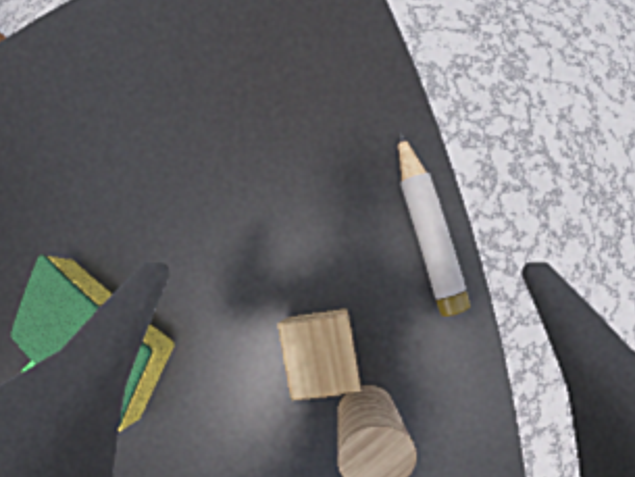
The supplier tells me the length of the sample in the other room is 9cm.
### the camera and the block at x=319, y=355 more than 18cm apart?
no

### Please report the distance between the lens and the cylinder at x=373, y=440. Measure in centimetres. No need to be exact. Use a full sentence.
The range from the camera to the cylinder at x=373, y=440 is 12cm.

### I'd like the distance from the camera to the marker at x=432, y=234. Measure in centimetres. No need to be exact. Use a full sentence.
The distance from the camera to the marker at x=432, y=234 is 17cm.

